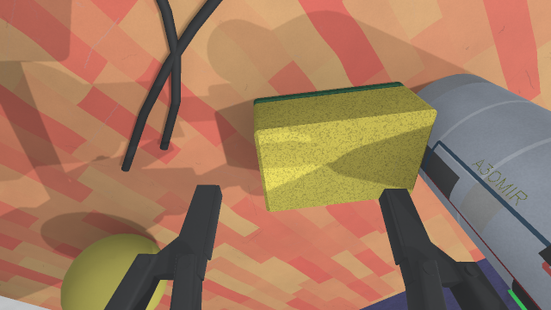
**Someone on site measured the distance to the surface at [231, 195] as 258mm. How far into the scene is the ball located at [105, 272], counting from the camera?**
About 217mm.

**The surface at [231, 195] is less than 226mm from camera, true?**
No.

